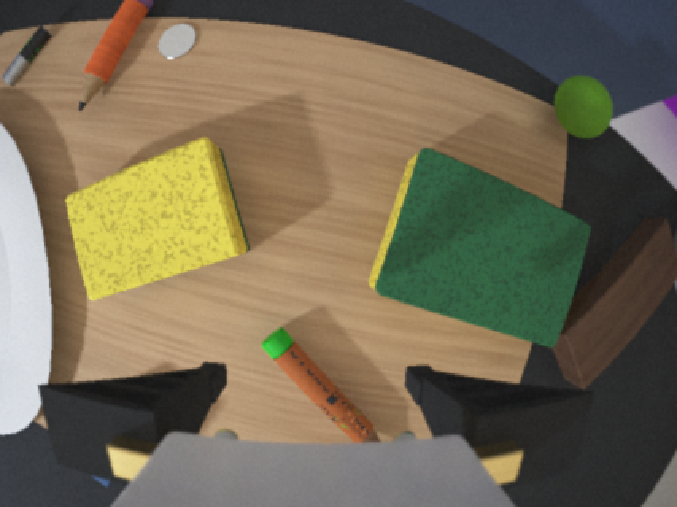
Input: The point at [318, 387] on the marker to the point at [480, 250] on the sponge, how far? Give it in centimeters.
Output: Looks like 10.6 centimeters.
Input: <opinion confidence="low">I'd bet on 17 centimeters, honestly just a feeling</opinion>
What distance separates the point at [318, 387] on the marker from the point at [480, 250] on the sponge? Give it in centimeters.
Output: Just about 10.6 centimeters.
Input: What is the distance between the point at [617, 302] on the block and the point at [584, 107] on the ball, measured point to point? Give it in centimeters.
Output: The distance is about 12.1 centimeters.
